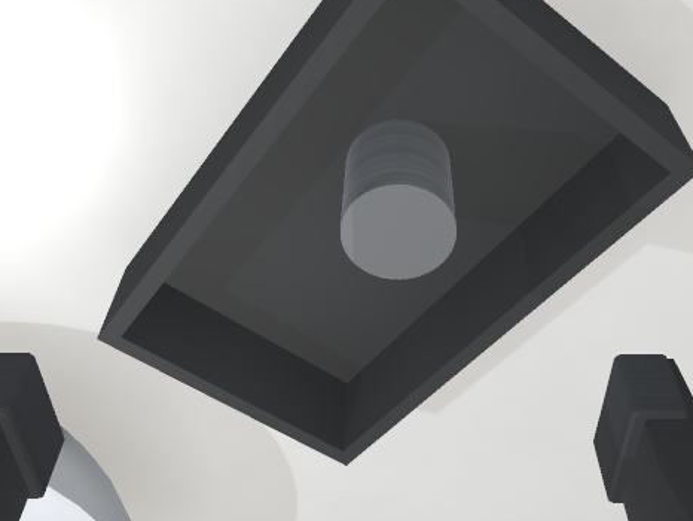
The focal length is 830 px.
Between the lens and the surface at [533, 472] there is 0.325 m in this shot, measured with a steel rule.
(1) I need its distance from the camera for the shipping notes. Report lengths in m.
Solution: 0.325 m
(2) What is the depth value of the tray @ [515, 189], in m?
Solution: ~0.243 m
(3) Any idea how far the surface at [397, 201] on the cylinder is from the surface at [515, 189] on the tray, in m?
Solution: ~0.051 m
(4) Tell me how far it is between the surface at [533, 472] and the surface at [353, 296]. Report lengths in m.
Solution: ~0.115 m
